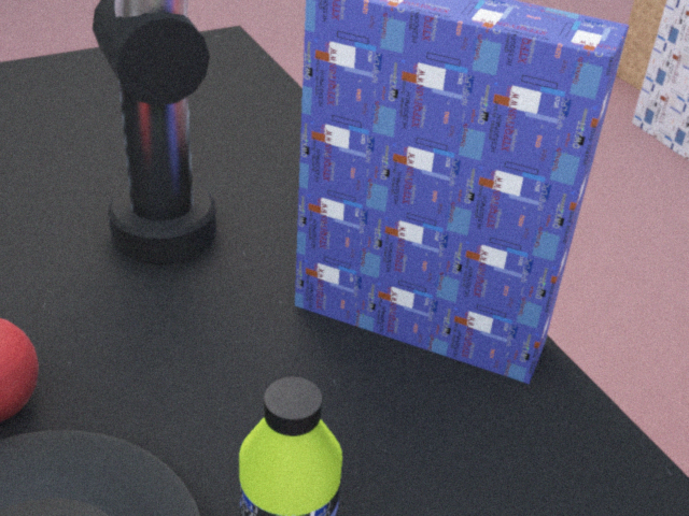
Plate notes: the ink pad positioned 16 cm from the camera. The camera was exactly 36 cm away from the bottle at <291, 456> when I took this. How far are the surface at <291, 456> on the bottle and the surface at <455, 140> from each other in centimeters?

~18.8 cm

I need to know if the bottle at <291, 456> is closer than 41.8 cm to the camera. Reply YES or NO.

YES

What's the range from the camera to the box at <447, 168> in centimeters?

~47.4 cm

